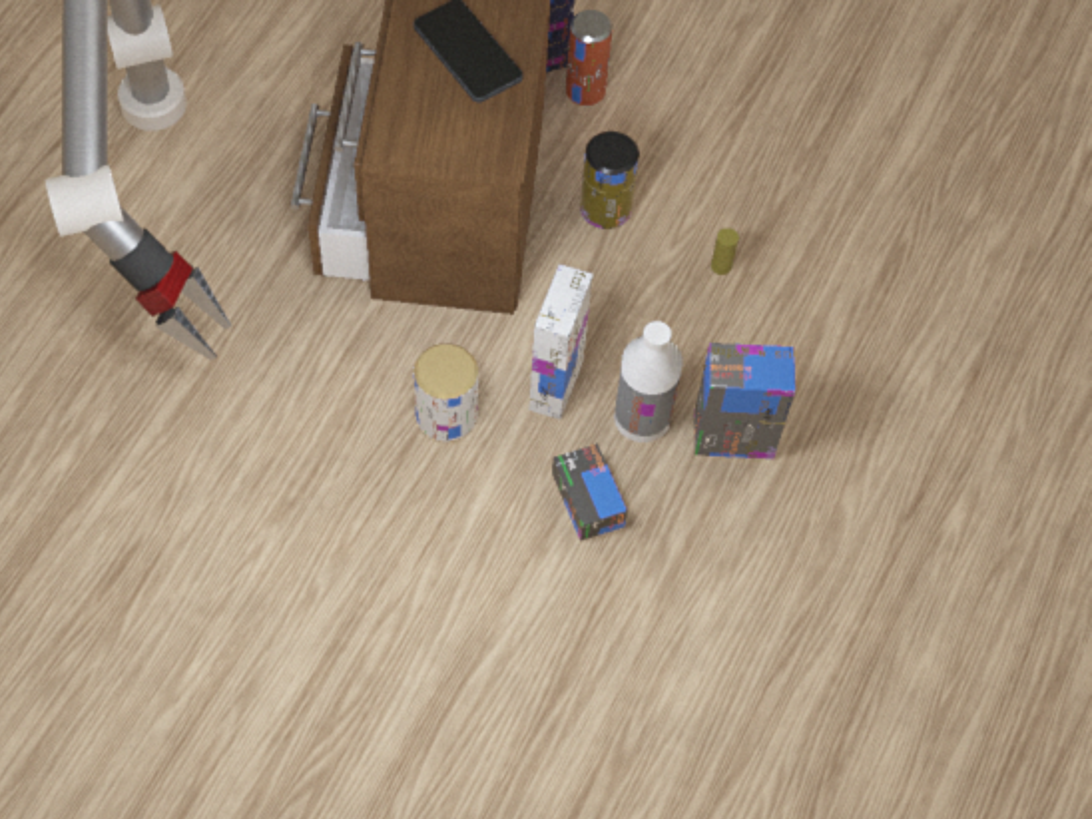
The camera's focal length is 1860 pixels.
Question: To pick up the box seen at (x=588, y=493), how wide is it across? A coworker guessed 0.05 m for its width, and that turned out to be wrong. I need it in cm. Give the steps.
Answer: Distance ≈ 213.8 cm
Endpoints: (564, 502), (613, 481)
Span in the image = √((613 − 564)² + (502 − 481)²) = 53 px
True span = distance × span in the image / focal length = 213.8 × 53 / 1860 = 6.1 cm
